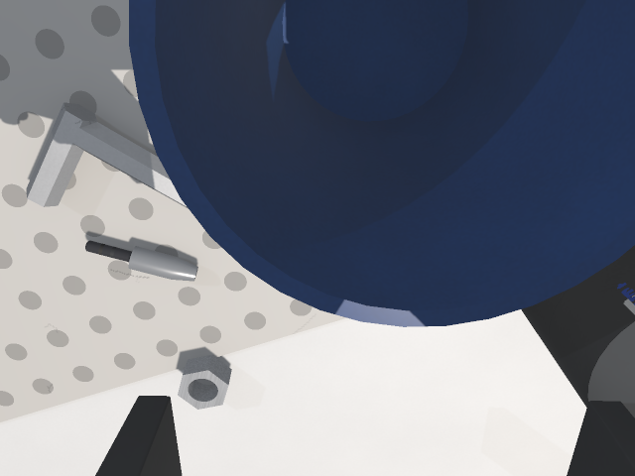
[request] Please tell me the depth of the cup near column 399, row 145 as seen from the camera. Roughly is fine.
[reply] ~0.12 metres
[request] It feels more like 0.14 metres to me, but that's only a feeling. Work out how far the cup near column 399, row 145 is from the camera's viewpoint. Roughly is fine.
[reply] ~0.12 metres
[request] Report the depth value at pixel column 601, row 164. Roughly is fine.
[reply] ~0.08 metres
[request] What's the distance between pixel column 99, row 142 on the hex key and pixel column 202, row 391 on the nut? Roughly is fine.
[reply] ~0.09 metres
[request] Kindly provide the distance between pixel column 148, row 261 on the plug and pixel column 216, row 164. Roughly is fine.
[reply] ~0.09 metres
